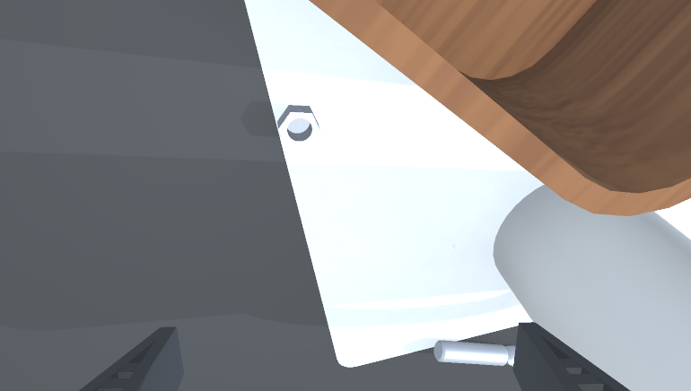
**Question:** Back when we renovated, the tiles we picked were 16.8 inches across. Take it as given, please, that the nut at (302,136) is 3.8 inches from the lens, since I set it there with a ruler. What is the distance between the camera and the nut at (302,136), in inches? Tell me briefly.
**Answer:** The camera depth at the nut at (302,136) is 3.8 inches.

